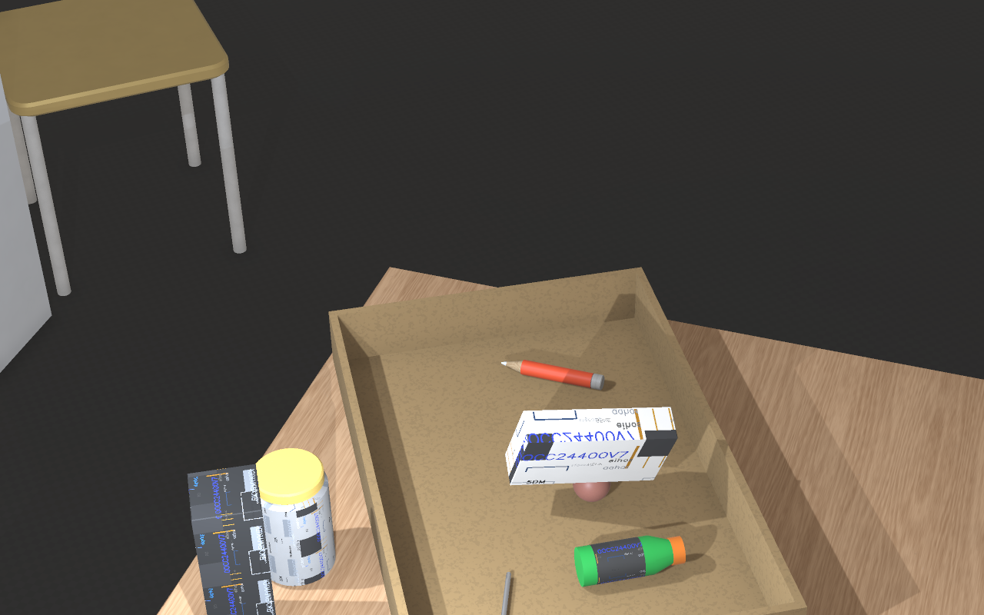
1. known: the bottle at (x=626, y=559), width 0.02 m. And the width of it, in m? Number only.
0.02
